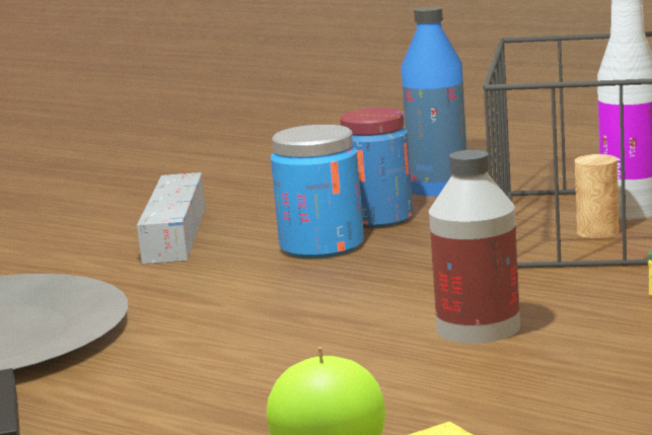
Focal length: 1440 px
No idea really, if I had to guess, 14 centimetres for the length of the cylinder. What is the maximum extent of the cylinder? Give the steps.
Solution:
Distance ≈ 135.6 cm
Edges: (595, 154), (598, 237)
Size in the image = sqrt((598 - 595)^2 + (237 - 154)^2) = 83 px
Actual size = distance * size in the image / focal length = 135.6 * 83 / 1440 = 7.8 cm
